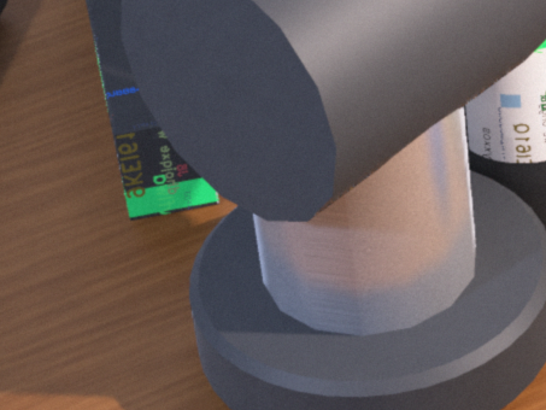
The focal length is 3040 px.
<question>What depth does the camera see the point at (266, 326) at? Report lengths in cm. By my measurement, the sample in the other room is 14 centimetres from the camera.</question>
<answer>I'd say 112.5 centimetres.</answer>
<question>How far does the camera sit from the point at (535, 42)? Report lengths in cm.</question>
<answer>Roughly 108.2 centimetres from the viewpoint.</answer>
